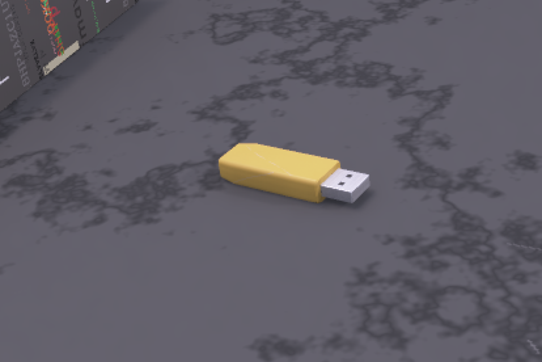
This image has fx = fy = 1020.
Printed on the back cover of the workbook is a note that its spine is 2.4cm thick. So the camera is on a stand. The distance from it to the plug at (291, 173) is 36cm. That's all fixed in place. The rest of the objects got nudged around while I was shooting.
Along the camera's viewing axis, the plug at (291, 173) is 36cm out.
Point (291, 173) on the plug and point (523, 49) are 15.1cm apart.
